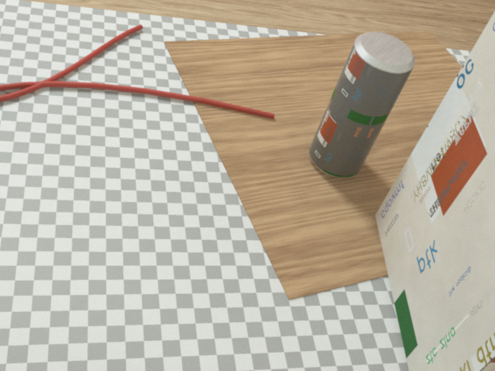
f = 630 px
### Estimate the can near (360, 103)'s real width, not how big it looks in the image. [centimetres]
5.2

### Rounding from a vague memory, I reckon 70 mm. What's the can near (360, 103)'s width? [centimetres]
5.2

